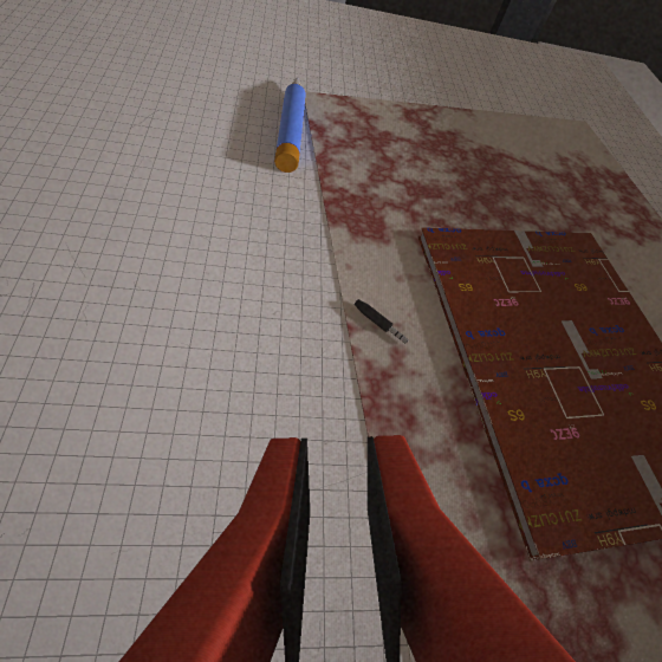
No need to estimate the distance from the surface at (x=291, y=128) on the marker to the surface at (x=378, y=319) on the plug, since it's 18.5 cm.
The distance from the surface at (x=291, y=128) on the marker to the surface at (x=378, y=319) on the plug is 18.5 cm.
